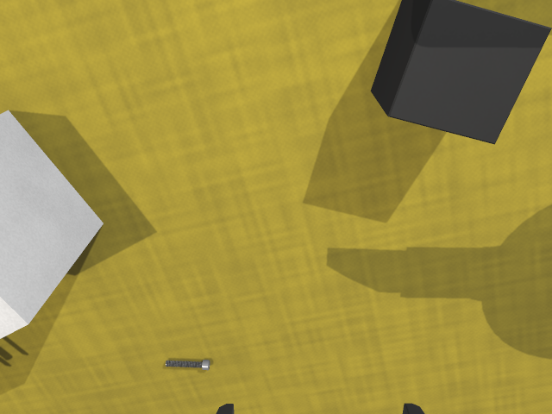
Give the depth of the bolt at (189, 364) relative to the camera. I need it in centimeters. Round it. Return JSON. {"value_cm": 22}
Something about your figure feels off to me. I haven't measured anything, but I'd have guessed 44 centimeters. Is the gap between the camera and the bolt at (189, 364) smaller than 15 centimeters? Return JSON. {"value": false}
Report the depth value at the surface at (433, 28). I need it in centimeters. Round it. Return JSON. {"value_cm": 12}
